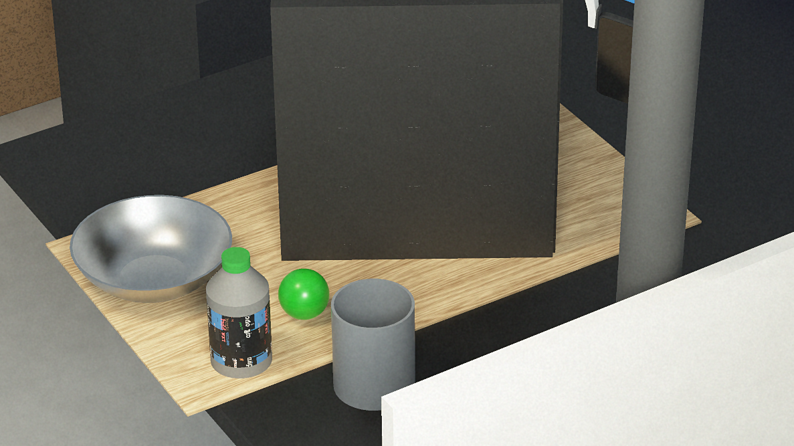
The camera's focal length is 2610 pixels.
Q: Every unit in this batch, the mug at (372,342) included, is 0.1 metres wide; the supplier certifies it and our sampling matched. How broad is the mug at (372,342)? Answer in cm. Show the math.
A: Actual size ≈ 10.0 cm (your figure)
No estimate is needed, so the answer is 10.0 cm.
